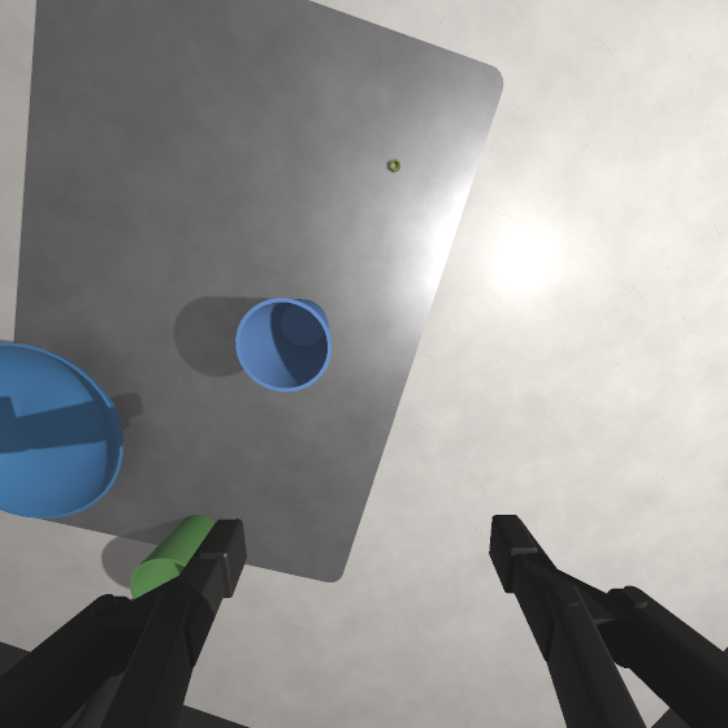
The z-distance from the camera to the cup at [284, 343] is 38.7 cm.
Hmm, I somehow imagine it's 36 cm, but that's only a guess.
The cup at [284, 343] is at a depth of 38.7 cm.
